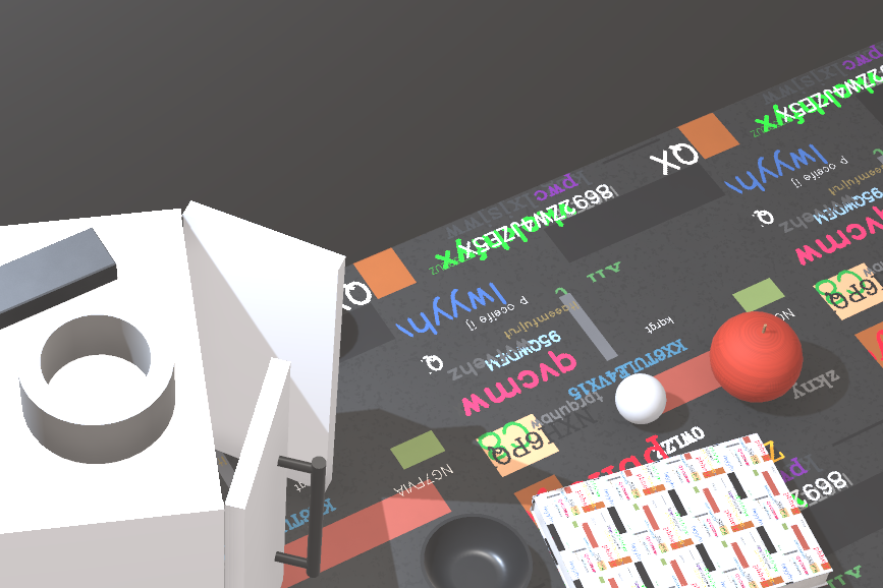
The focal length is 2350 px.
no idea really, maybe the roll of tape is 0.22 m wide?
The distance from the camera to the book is 1.91 m.
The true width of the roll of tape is 0.11 m.
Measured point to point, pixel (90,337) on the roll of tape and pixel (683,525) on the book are 0.56 m apart.
